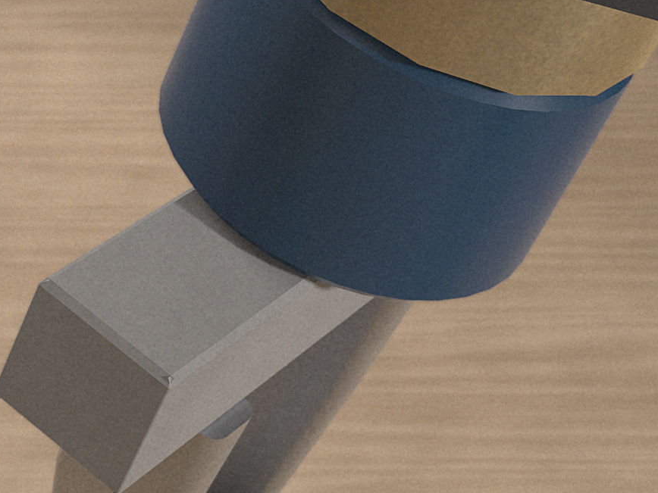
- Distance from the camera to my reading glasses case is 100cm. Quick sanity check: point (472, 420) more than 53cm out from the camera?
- yep
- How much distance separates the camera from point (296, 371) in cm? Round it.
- approx. 44cm
